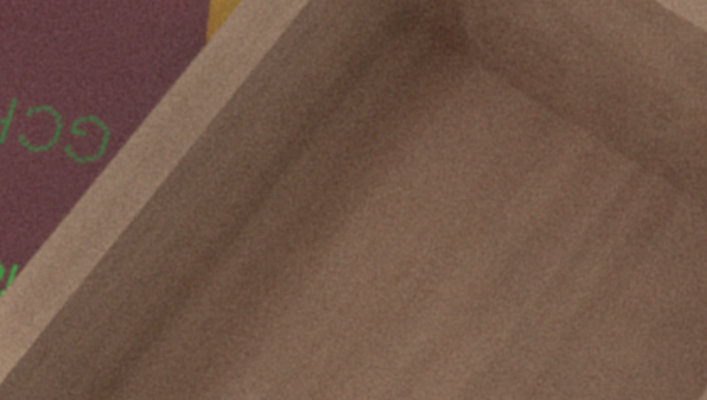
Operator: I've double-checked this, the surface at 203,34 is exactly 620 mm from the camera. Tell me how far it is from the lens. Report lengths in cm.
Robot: 62 centimetres
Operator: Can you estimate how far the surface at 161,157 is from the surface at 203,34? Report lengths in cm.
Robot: approx. 8 centimetres
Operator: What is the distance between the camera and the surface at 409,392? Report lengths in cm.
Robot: approx. 58.6 centimetres
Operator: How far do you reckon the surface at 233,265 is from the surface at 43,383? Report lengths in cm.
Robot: approx. 6 centimetres
